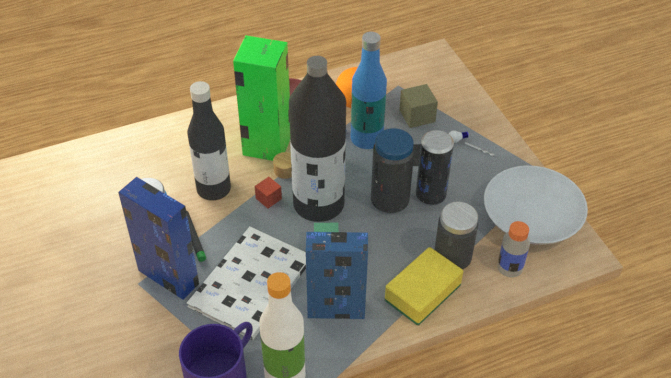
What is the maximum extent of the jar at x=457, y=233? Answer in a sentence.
The true length of the jar at x=457, y=233, not its pixel size, is 0.1 meters.
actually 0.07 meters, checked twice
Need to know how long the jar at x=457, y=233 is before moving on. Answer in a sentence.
Along its longest axis, the jar at x=457, y=233 measures 0.07 meters.
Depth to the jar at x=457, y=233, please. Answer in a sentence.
The distance between the lens and the jar at x=457, y=233 is 1.01 meters.
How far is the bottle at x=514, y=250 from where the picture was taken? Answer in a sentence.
In camera coordinates, the bottle at x=514, y=250 has a depth of 1.02 meters.
